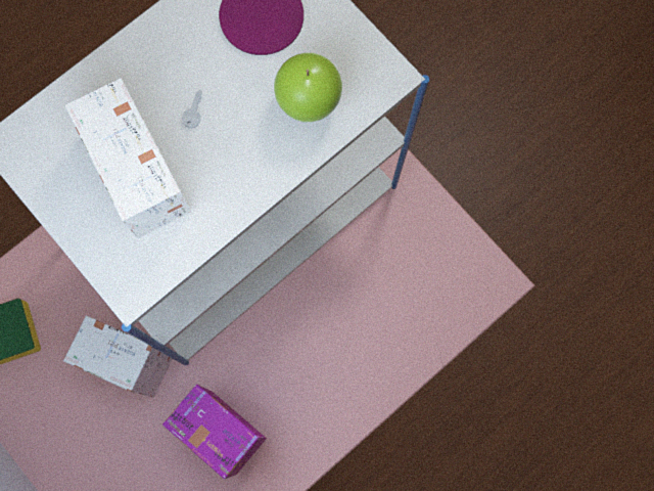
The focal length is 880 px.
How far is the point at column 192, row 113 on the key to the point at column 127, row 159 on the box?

11 centimeters.

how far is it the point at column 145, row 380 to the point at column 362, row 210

39 centimeters.

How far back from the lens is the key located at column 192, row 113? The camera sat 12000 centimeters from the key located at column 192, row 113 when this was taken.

12000 centimeters can't be right. It looks like about 90 centimeters.

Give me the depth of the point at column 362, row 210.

127 centimeters.

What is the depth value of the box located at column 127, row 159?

81 centimeters.

